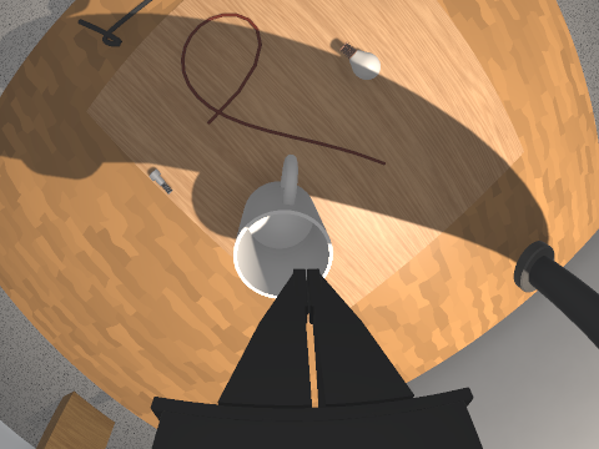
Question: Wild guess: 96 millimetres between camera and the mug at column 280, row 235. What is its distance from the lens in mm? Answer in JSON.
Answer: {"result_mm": 342}

